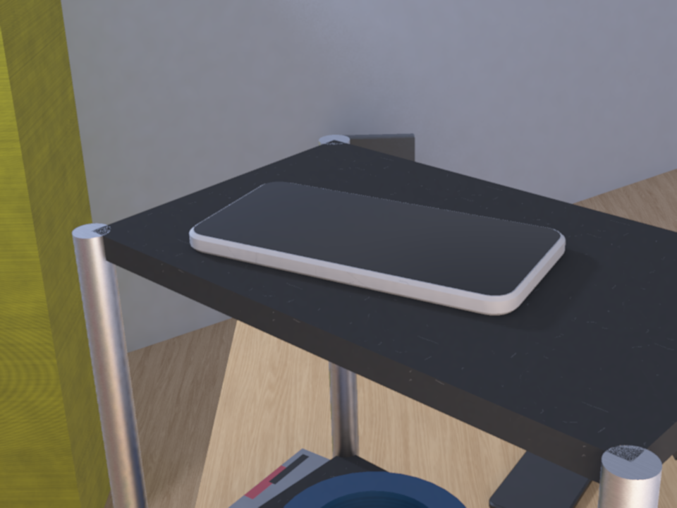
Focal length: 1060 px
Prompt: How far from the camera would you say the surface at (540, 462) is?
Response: 40.3 inches

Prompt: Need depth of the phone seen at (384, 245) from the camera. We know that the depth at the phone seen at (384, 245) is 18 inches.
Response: 18 inches

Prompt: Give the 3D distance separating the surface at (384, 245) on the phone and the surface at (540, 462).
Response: 25.8 inches

